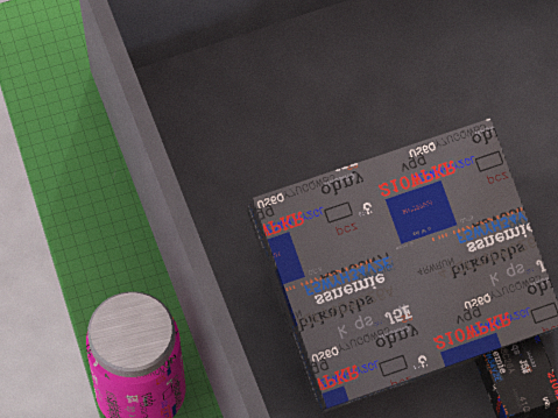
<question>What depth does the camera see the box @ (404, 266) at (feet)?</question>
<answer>Around 6.8 ft.</answer>
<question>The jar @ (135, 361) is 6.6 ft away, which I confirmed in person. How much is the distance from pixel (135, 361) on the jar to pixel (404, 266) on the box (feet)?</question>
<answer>Around 0.7 ft.</answer>
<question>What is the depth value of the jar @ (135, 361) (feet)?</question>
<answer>6.6 ft.</answer>
